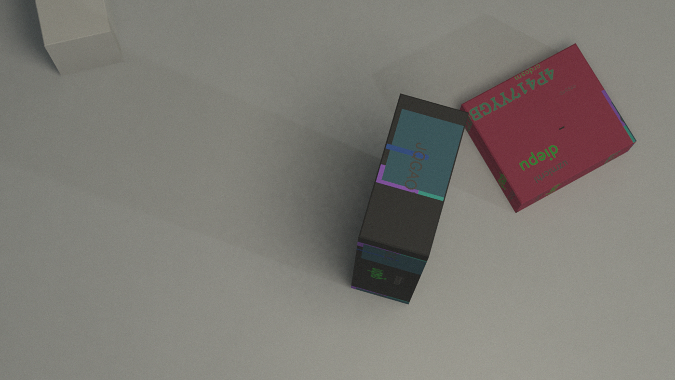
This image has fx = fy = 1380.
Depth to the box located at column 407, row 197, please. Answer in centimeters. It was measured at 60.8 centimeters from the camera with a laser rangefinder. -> 60.8
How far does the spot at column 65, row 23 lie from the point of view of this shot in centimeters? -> 71.9
